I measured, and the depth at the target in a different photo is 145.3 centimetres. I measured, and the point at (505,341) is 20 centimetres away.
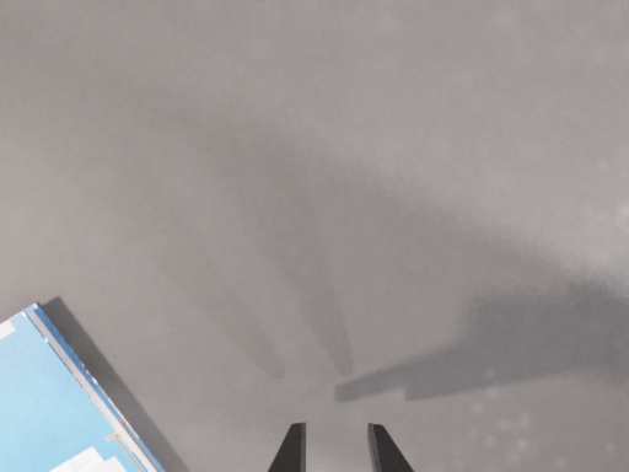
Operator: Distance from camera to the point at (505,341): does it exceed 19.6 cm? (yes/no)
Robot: Yes.
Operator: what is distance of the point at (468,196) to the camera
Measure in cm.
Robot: 18.8
